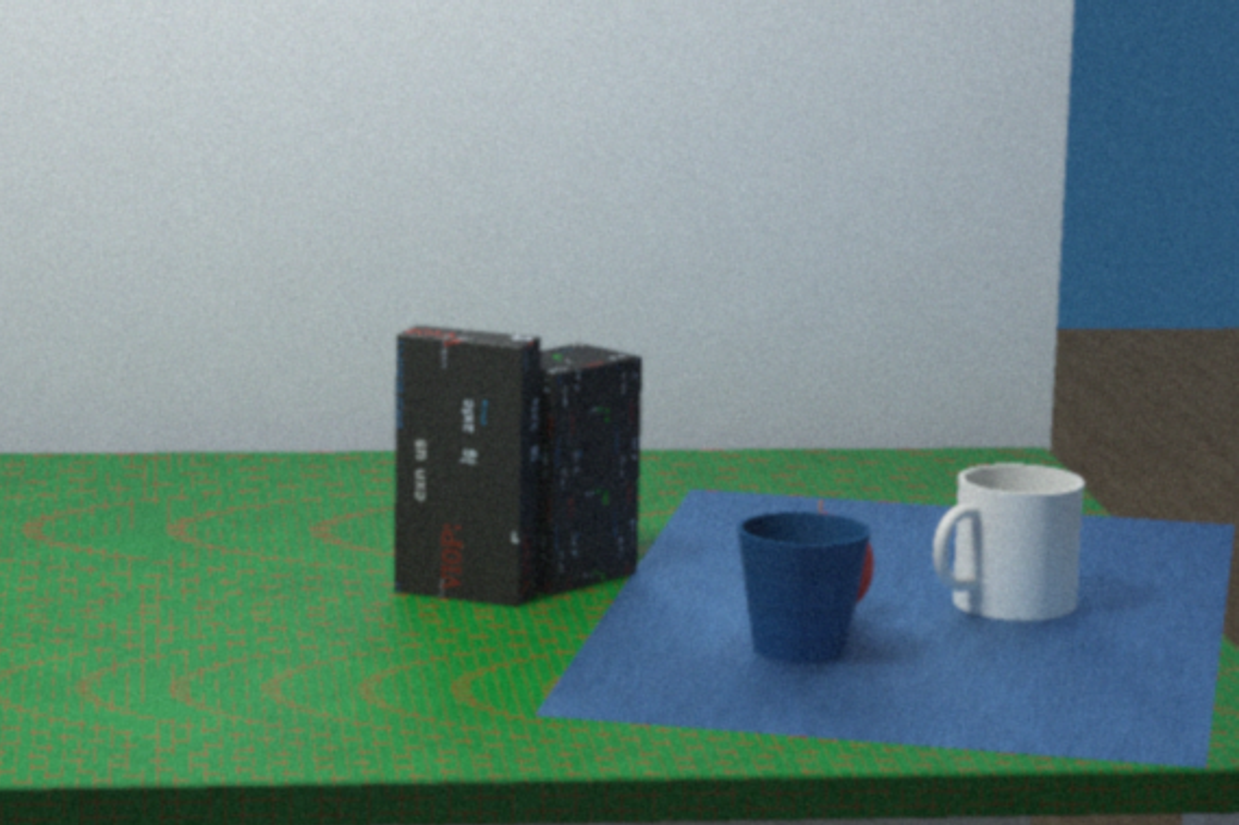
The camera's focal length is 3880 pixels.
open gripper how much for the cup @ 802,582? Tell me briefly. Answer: Somewhere near 0.08 metres.
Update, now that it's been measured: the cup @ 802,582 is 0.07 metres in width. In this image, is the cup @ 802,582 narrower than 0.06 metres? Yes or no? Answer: no
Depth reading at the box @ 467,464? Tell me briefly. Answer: 2.51 metres.
